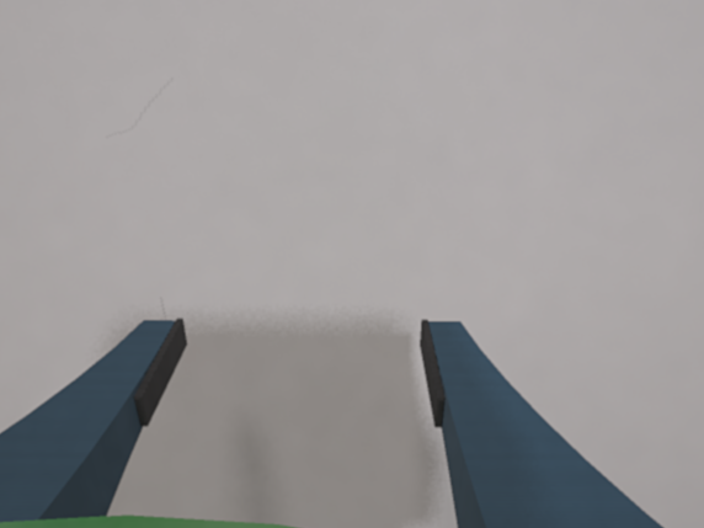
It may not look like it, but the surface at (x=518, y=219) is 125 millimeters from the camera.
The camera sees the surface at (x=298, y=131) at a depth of 116 millimeters.
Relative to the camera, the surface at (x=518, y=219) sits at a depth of 125 millimeters.
